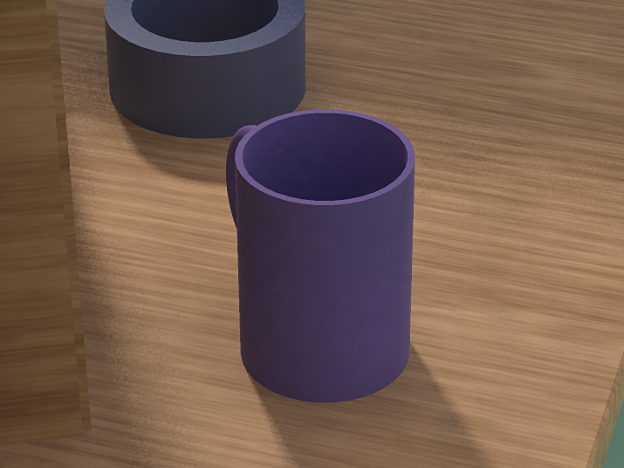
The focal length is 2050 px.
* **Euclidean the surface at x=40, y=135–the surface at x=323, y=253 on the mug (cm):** 12.8
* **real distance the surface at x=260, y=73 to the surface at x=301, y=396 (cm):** 22.3
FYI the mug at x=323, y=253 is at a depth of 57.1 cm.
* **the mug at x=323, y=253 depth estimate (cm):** 57.1
